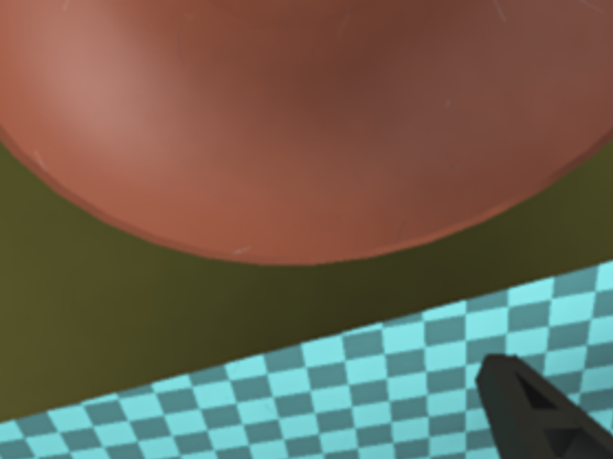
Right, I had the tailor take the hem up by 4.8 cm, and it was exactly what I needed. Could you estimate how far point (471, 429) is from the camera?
approximately 40.1 cm

